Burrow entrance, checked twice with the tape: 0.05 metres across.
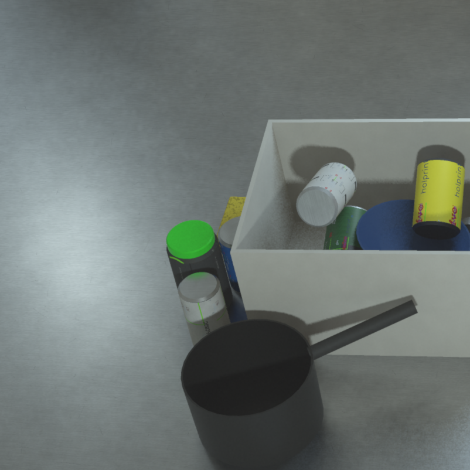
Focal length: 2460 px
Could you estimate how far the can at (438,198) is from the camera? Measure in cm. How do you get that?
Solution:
Physical size ≈ 12.5 cm
Edge pixels: (435, 239), (441, 158)
Apparent size = √((441 - 435)² + (239 - 158)²) = 81 px
Depth = focal length · physical size / apparent size = 2460 · 12.5 / 81 = 379.6 cm
